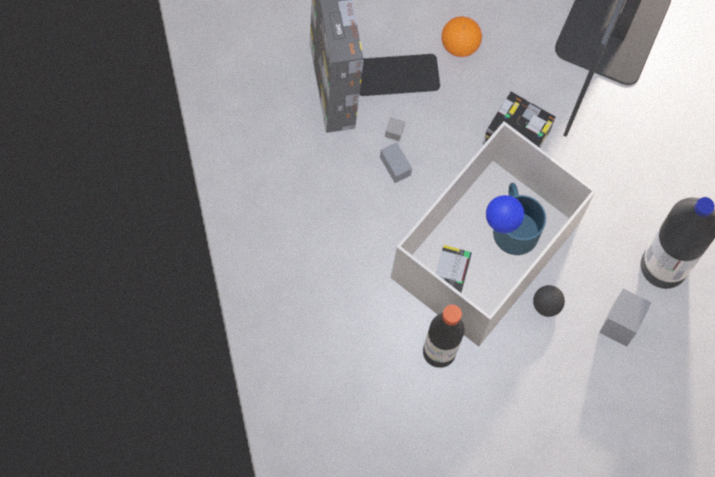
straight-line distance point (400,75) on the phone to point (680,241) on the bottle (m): 0.64
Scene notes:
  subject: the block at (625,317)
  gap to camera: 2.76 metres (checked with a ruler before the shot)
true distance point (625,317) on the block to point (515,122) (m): 0.38
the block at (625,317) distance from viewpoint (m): 2.76
